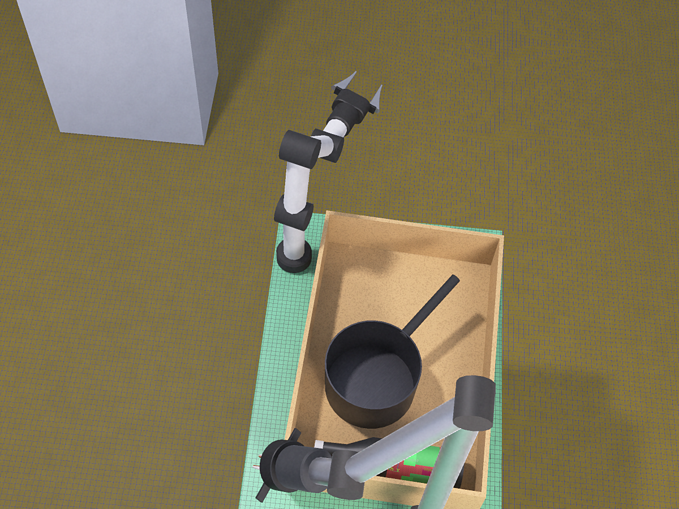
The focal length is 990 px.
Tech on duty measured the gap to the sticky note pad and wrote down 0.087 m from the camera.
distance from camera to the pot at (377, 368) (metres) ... 2.14
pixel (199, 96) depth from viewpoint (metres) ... 3.22
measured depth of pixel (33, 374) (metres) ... 2.95
